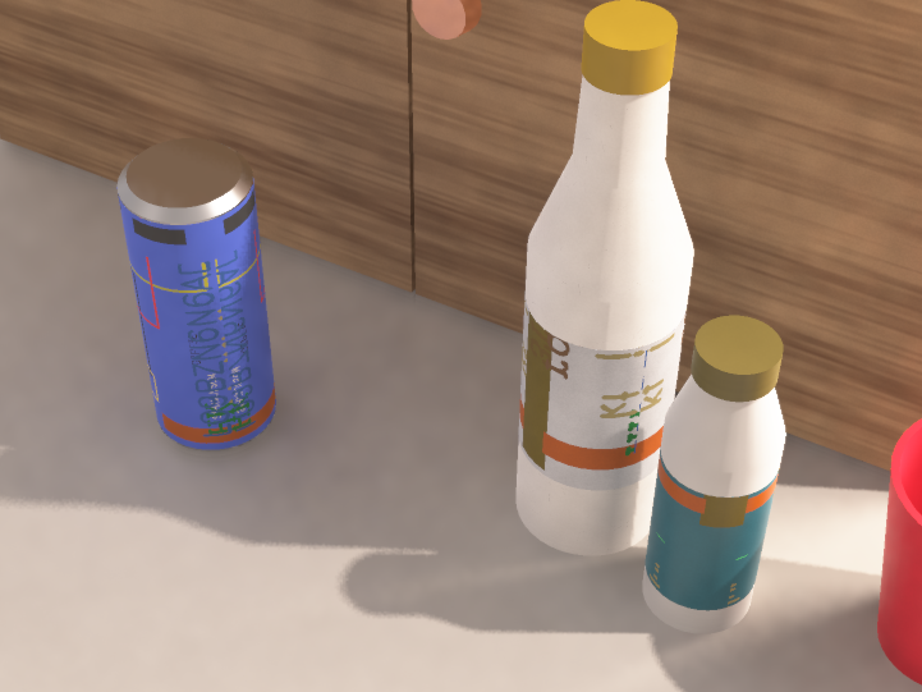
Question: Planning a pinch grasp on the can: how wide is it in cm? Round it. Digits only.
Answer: 5

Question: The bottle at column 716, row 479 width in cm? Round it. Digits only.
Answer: 4

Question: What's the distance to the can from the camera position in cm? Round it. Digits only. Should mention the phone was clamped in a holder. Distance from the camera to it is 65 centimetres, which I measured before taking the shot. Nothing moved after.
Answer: 65

